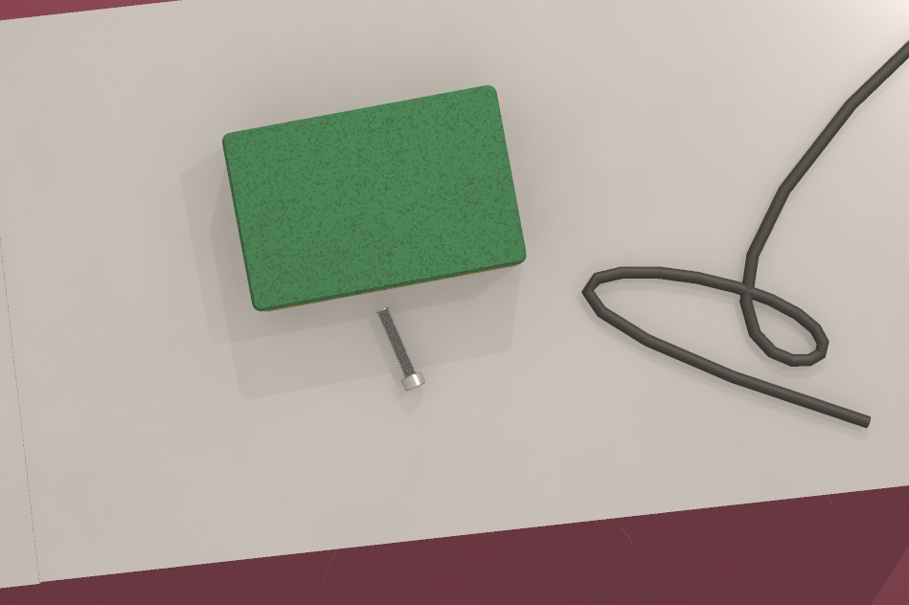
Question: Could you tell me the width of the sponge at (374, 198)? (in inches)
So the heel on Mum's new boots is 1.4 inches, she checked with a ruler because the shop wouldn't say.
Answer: 2.4

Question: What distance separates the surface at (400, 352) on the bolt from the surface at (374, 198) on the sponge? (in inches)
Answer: 2.2

